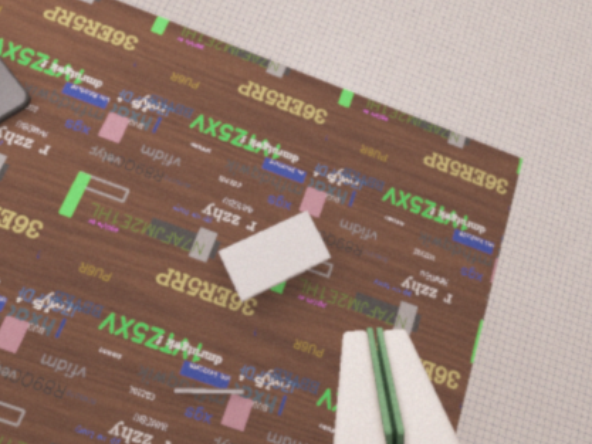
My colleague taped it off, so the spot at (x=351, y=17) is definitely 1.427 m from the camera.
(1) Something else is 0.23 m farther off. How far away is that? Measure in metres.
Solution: 1.657 m
